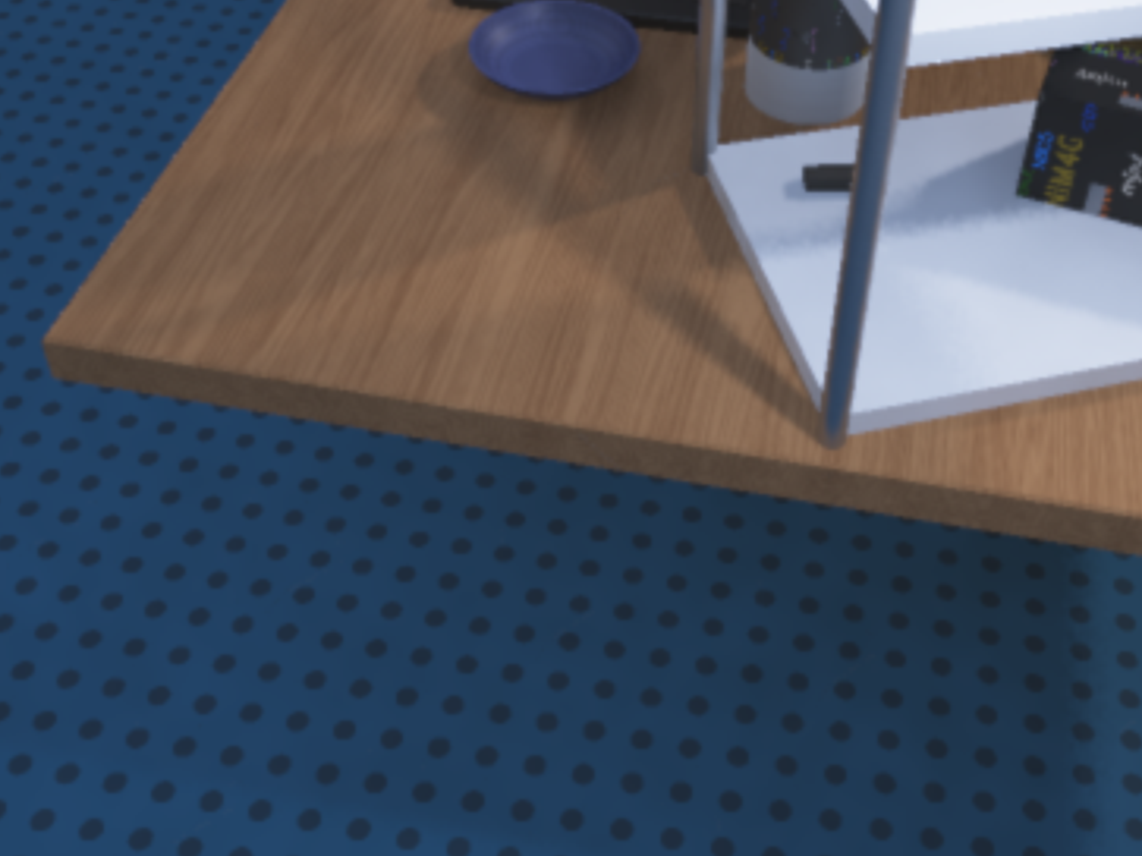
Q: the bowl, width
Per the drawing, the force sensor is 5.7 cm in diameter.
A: 10.4 cm
